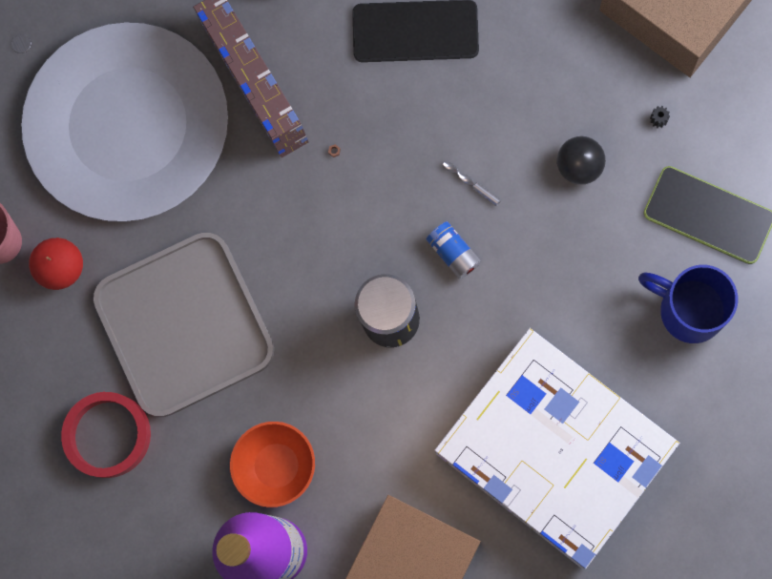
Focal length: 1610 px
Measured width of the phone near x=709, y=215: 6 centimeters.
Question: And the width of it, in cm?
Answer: 6 centimetres.

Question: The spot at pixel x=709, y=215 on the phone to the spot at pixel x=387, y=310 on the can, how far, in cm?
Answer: 35 centimetres.

